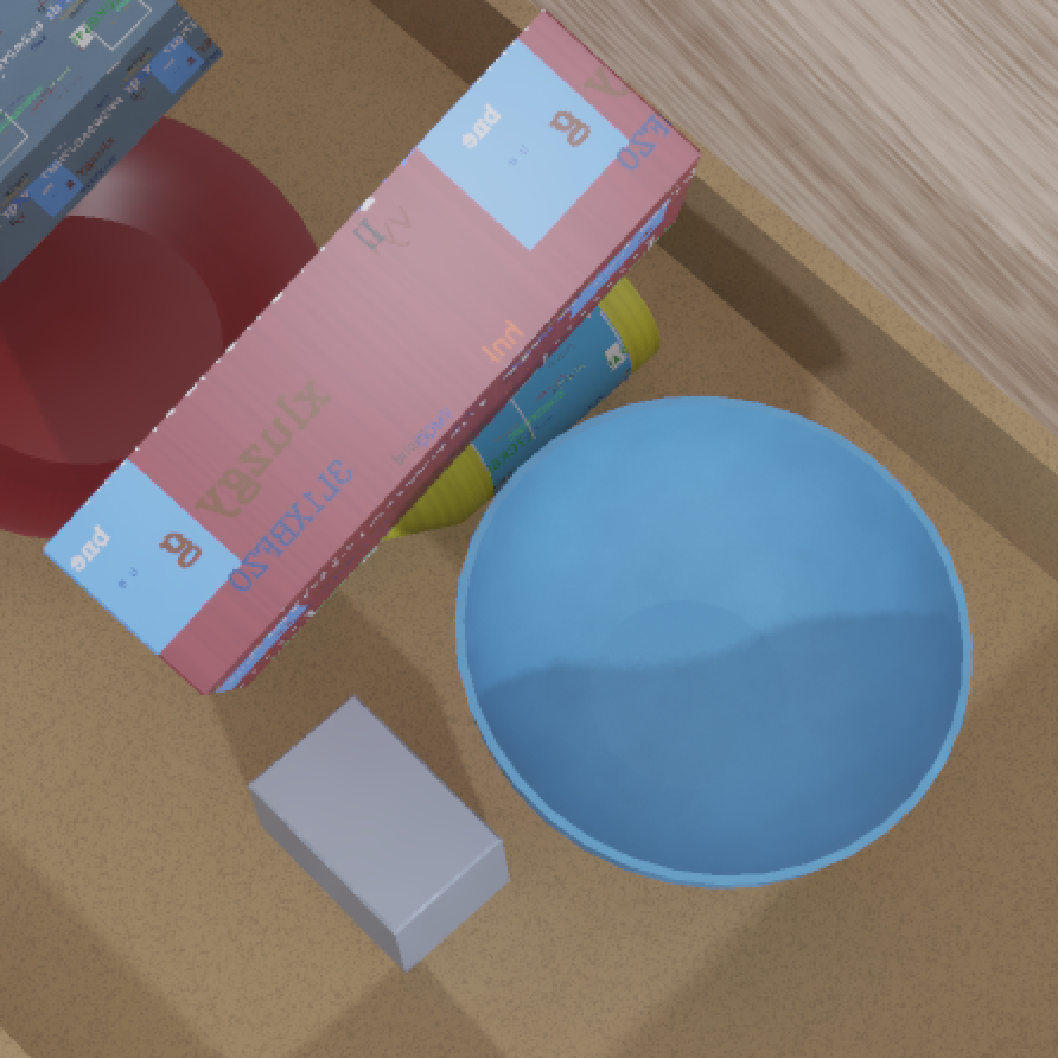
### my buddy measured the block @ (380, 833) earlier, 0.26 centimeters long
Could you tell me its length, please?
Roughly 8.2 centimeters. The 0.26 centimeters figure must have the wrong number or unit.

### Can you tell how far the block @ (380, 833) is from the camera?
~110.3 centimeters

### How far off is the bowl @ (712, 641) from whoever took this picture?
~113.5 centimeters

